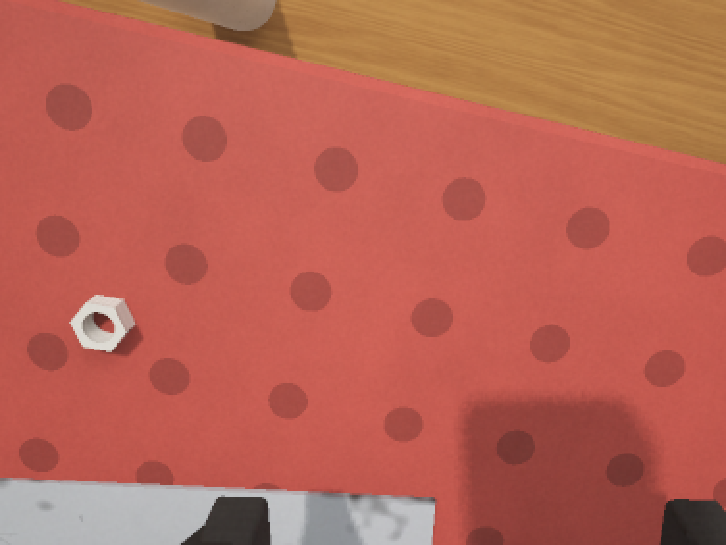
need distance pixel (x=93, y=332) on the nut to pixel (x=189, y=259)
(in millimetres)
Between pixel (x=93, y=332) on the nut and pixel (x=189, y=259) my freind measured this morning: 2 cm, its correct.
20 mm

